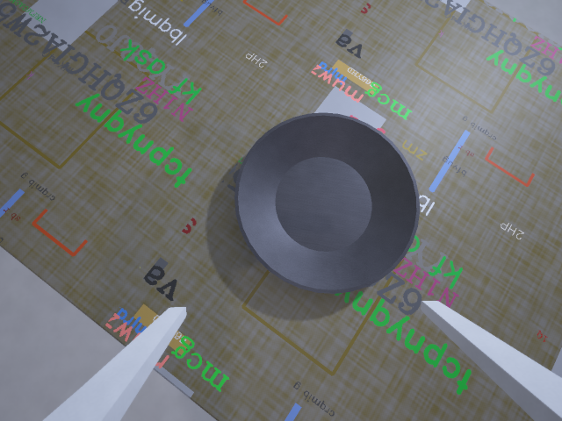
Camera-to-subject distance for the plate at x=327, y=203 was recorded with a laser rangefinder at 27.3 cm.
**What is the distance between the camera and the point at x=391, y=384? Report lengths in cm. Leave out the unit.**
24.6

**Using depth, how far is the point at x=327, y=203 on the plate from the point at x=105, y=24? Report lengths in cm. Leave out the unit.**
29.8

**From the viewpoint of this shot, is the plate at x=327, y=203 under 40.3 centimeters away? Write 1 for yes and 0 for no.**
1

